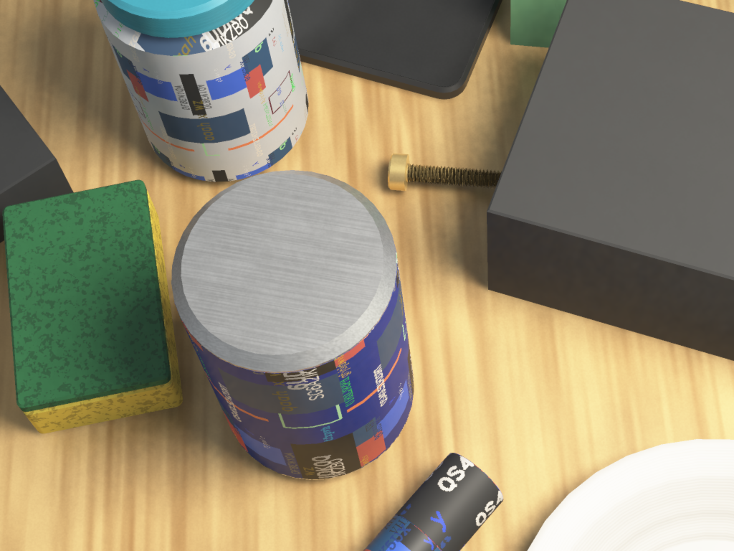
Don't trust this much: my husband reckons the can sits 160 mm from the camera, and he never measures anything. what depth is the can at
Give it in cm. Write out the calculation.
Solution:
True size ~ 7.3 cm
Edge pixels: (203, 369), (399, 280)
Size in the image = sqrt((399 - 203)**2 + (369 - 280)**2) = 215 px
Focal length ~ 1440 px
Distance = focal length * true size / size in the image = 1440 * 7.3 / 215 = 48.9 cm
